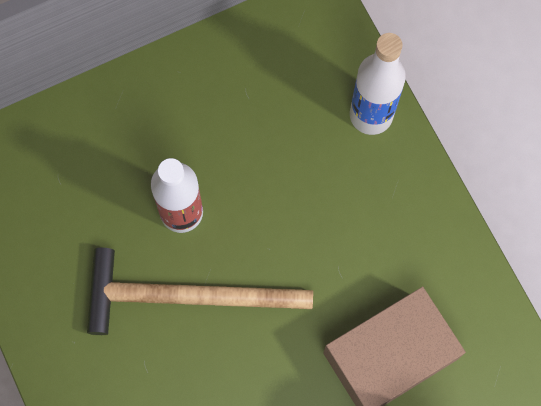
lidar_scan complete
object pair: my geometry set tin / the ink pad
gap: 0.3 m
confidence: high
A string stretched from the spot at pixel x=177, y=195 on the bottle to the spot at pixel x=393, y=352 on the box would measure 0.3 m.
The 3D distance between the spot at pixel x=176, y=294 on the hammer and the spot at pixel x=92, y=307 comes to 0.1 m.
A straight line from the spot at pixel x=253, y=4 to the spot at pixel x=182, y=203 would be 0.4 m long.
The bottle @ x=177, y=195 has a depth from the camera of 1.4 m.
